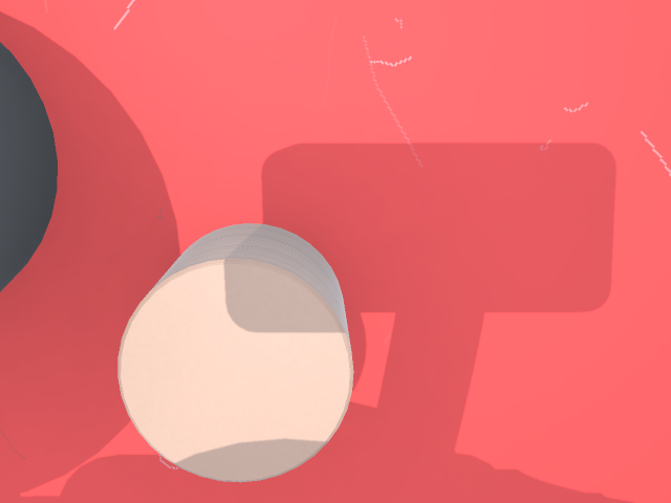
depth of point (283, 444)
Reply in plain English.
In camera coordinates, point (283, 444) has a depth of 116 millimeters.
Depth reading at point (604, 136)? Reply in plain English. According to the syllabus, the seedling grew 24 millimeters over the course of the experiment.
The distance from the camera to point (604, 136) is 142 millimeters.
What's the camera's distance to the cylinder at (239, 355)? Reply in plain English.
In camera coordinates, the cylinder at (239, 355) has a depth of 113 millimeters.
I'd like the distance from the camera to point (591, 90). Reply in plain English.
Point (591, 90) is at a depth of 140 millimeters.
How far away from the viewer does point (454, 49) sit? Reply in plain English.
Point (454, 49) has a depth from the camera of 138 millimeters.
